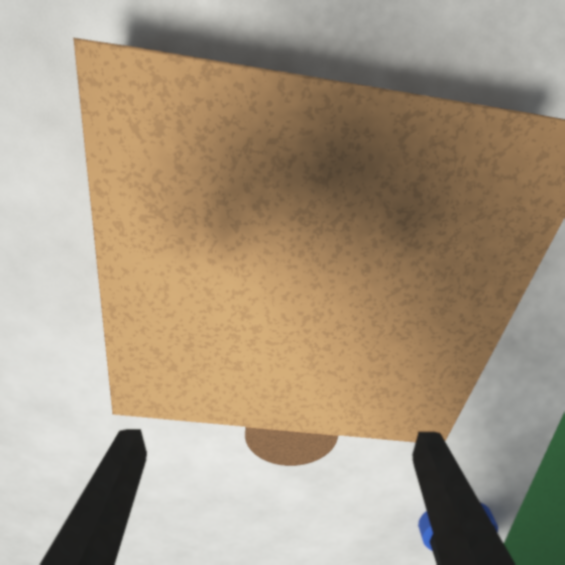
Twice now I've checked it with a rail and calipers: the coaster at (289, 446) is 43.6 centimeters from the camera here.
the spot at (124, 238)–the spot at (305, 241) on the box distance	11.1 centimeters
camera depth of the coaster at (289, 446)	43.6 centimeters
